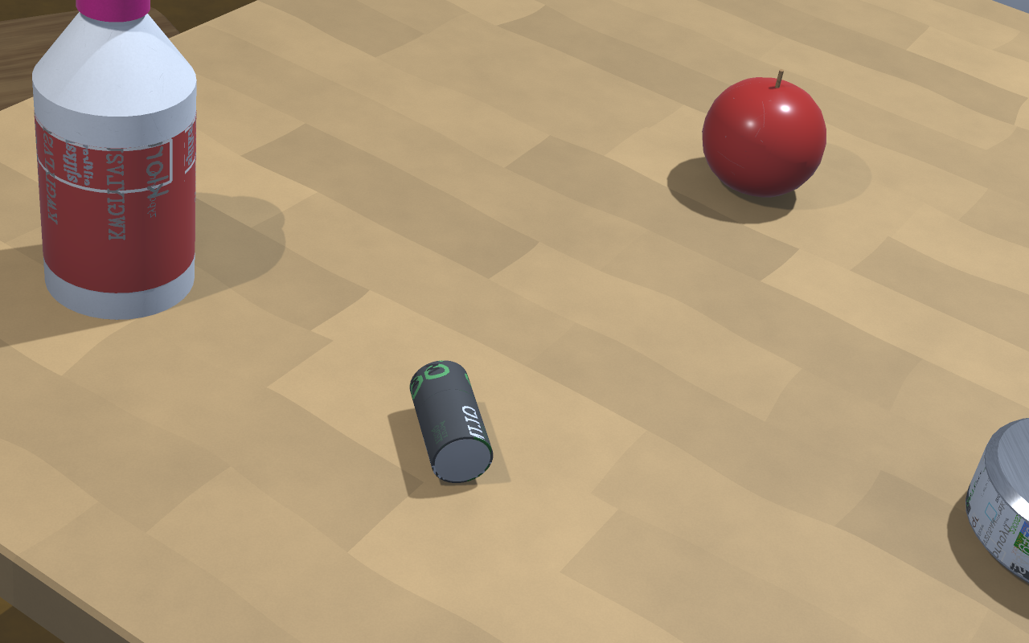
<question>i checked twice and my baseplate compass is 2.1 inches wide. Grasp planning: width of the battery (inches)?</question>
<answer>1 inch.</answer>
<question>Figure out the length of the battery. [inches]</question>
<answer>2.2 inches.</answer>
